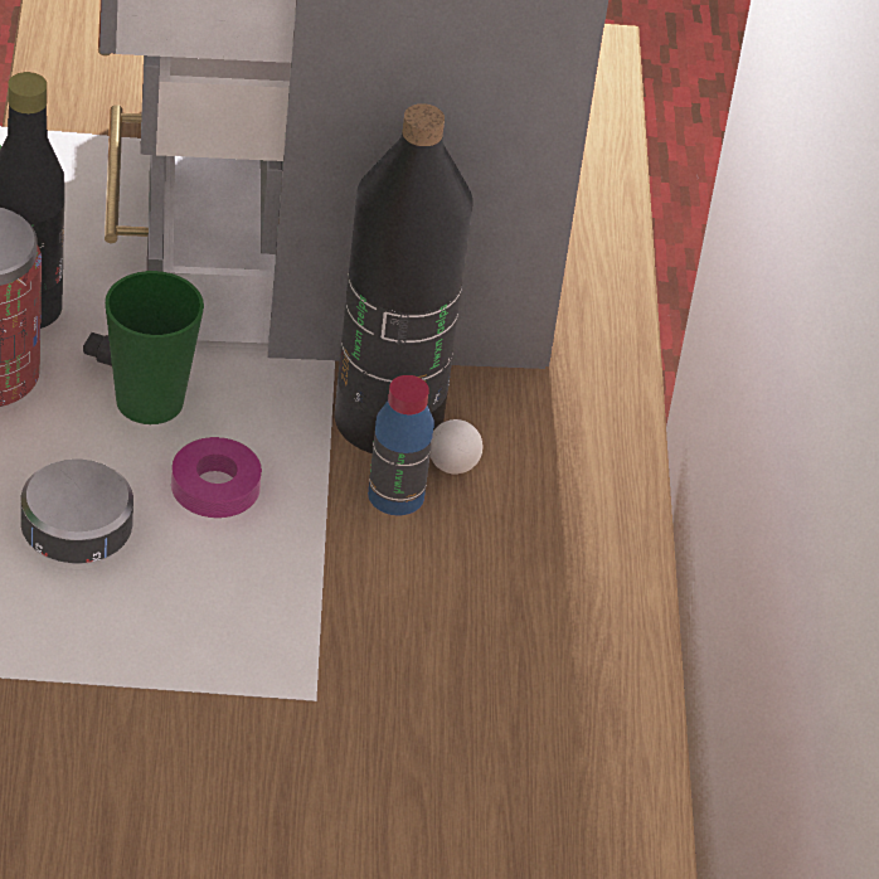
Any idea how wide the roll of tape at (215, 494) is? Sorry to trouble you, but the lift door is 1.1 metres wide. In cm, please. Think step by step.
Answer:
Depth ~ 257.4 cm
Endpoints: (171, 477), (260, 477)
Span in pixels = 260 - 171 = 89 px
Focal length ~ 3330 px
Real span = depth * span in pixels / focal length = 257.4 * 89 / 3330 = 6.9 cm
